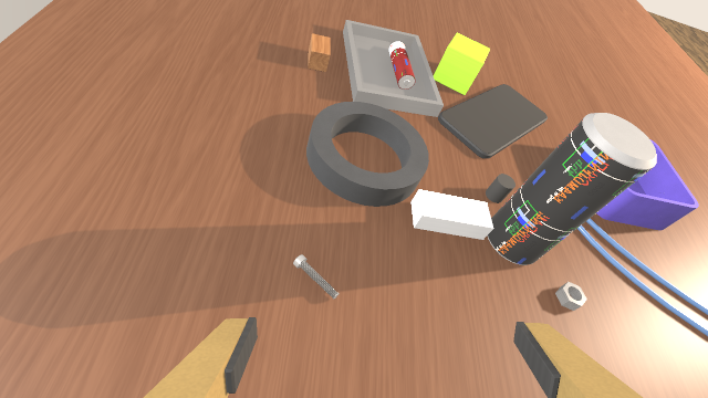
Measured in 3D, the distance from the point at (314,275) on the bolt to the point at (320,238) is 38 mm.
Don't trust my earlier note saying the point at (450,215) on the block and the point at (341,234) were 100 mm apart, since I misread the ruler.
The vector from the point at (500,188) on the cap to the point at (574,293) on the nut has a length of 110 mm.
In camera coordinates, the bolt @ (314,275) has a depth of 278 mm.
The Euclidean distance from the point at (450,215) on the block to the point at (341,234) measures 96 mm.
